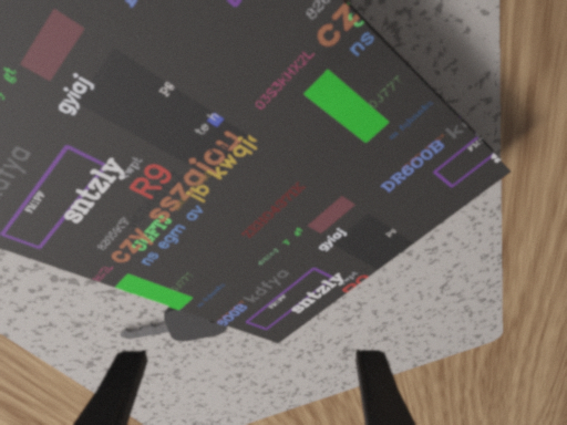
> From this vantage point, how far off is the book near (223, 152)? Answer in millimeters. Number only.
146
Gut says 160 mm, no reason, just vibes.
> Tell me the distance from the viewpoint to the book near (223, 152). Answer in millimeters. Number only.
146
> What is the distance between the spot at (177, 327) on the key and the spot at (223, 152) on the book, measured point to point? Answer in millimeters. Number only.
108
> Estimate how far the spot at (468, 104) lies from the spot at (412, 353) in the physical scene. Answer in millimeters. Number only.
171
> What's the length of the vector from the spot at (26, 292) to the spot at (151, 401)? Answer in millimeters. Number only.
111
